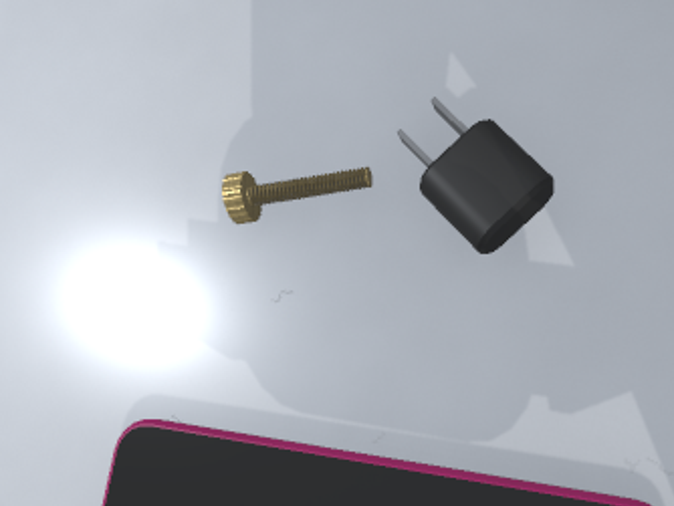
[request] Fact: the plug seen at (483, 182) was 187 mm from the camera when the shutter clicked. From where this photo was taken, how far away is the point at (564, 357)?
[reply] The depth of the point at (564, 357) is 184 mm.
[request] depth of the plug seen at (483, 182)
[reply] Seen from the camera, the plug seen at (483, 182) lies at a depth of 187 mm.
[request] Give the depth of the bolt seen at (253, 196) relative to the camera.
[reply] The bolt seen at (253, 196) is at a depth of 215 mm.
